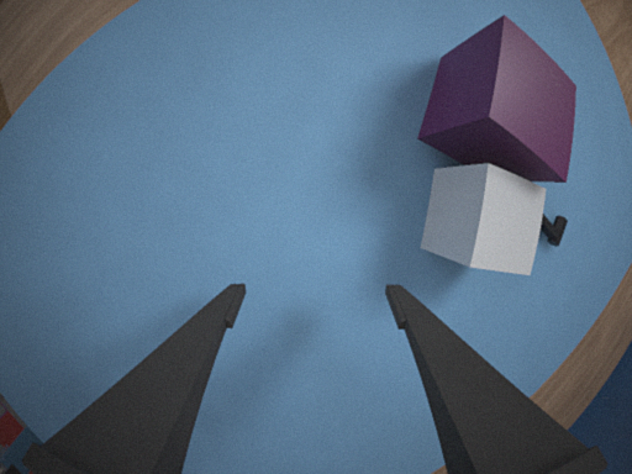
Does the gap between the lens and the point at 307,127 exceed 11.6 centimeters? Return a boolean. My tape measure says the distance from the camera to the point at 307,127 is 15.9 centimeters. True
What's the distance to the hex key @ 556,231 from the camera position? 19 centimeters
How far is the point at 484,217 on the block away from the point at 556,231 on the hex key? 14 centimeters
